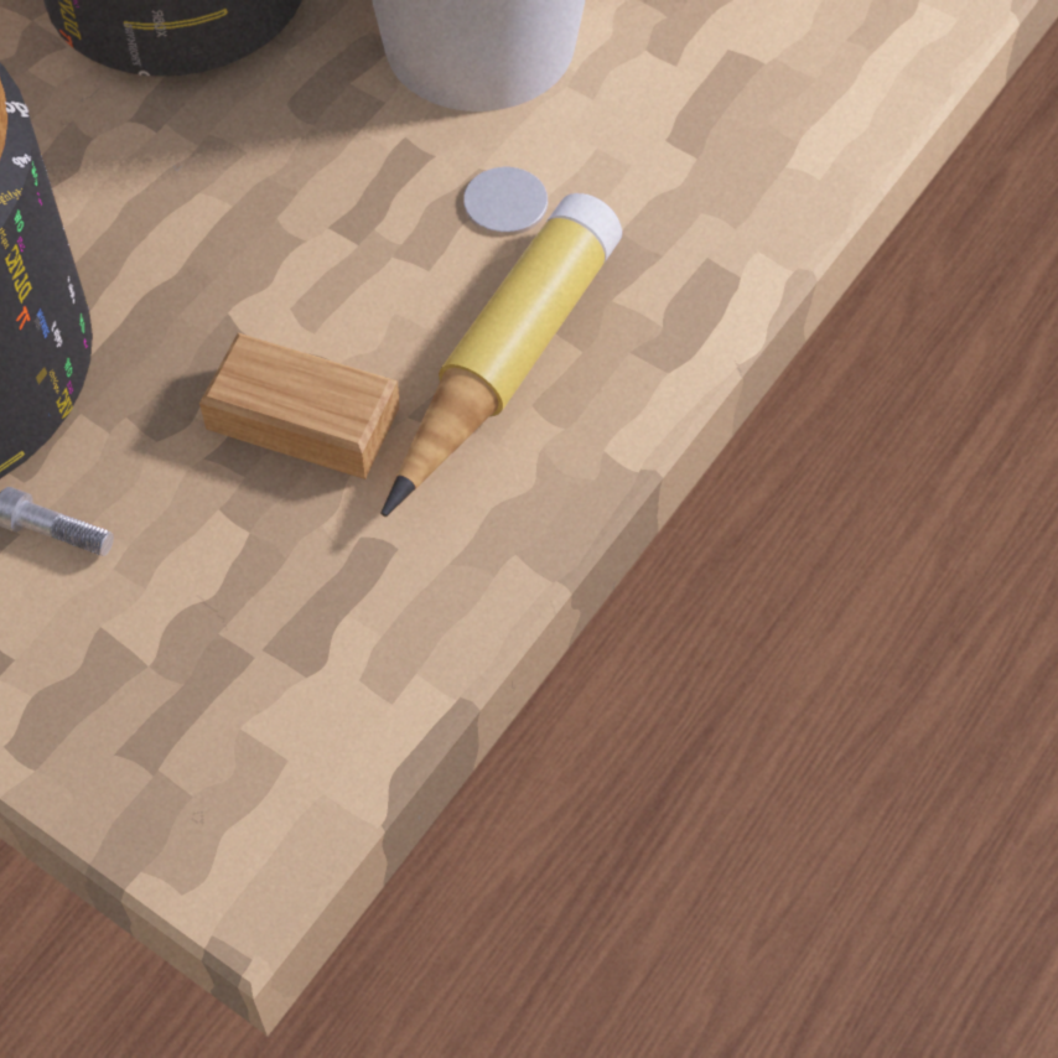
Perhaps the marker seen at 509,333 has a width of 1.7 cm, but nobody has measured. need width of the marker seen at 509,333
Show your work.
Depth: about 44.8 cm
Endpoints: (463, 338), (523, 379)
Size in the image = sqrt((523 - 463)^2 + (379 - 338)^2) = 73 px
Focal length: about 1930 px
Actual size = depth * size in the image / focal length = 44.8 * 73 / 1930 = 1.7 cm
